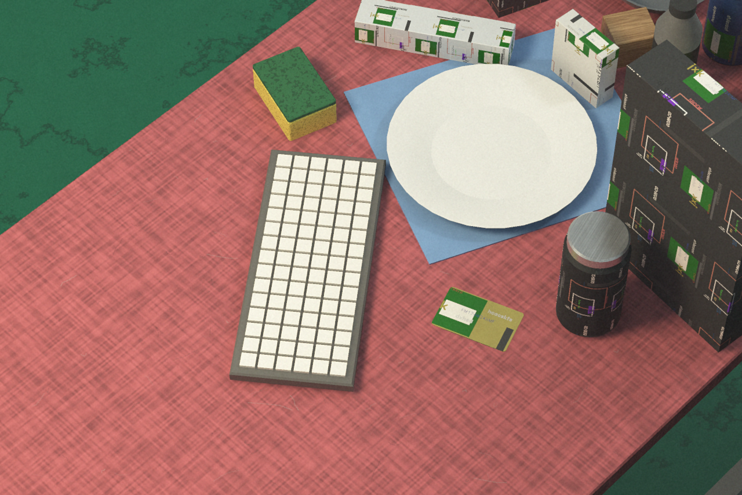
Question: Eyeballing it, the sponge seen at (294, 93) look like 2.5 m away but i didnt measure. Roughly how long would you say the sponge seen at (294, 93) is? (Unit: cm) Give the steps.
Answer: Depth ≈ 236.6 cm
Endpoints: (271, 57), (318, 129)
Size in the image = √((318 - 271)² + (129 - 57)²) = 86 px
Focal length ≈ 2070 px
True size = depth · size in the image / focal length = 236.6 · 86 / 2070 = 9.8 cm
